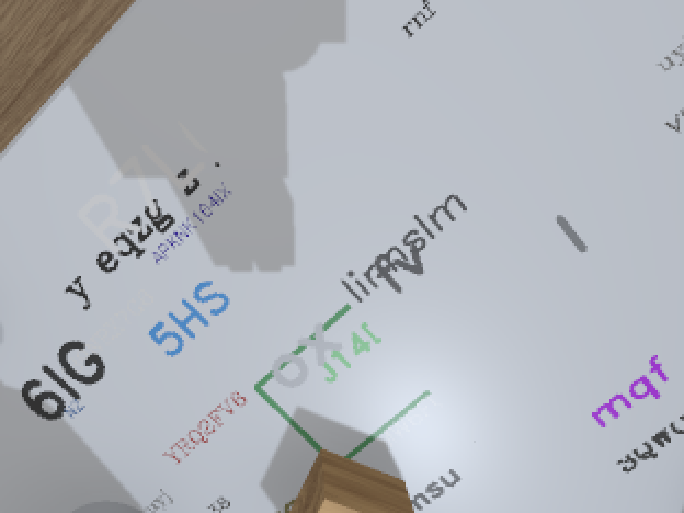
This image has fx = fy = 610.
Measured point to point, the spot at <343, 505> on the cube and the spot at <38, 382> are 0.12 meters apart.
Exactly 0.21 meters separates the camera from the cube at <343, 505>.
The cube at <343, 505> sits 0.21 meters from the camera.
